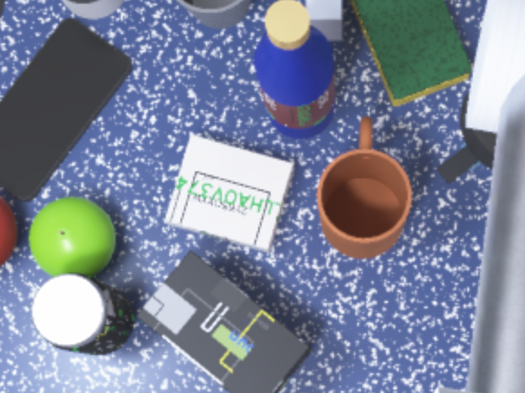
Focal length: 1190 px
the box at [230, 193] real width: 9.3 cm
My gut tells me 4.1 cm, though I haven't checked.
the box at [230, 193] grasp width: 9.3 cm
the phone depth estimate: 102.1 cm
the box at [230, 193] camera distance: 99.4 cm
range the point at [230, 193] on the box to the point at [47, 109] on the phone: 17.8 cm
